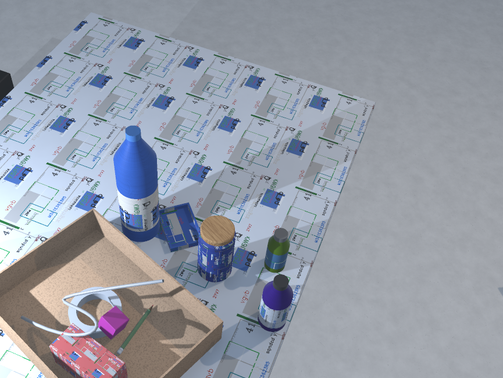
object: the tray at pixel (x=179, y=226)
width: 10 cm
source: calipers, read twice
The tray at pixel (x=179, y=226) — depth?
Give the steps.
Actual size = 10.0 cm (given)
Endpoints: (163, 231), (196, 222)
Size in the image = sqrt((196 - 163)^2 + (231 - 222)^2) = 34 px
Focal length ≈ 600 px
Distance from the camera = focal length * actual size / size in the image = 600 * 10.0 / 34 = 176.5 cm
